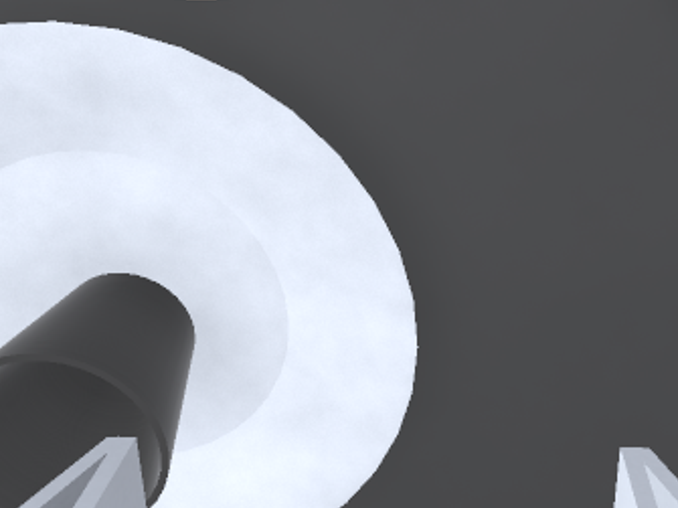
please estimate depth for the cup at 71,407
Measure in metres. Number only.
0.42
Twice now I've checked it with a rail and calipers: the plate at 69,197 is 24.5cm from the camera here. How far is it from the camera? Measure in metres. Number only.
0.245
